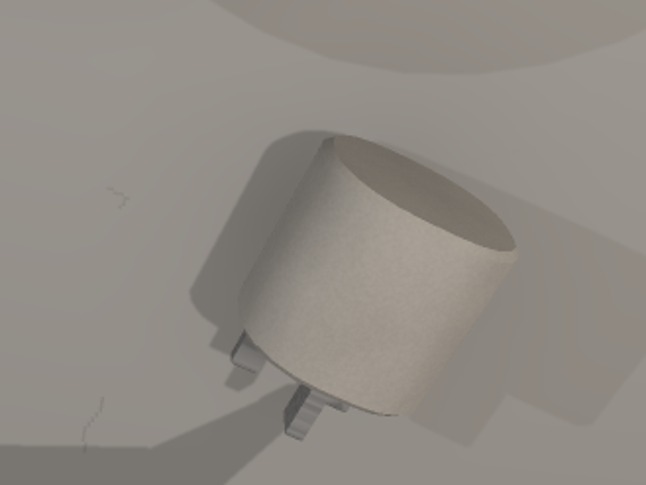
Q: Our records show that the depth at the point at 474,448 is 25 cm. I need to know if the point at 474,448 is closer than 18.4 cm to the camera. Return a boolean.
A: False
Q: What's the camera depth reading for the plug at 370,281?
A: Roughly 18.6 cm.
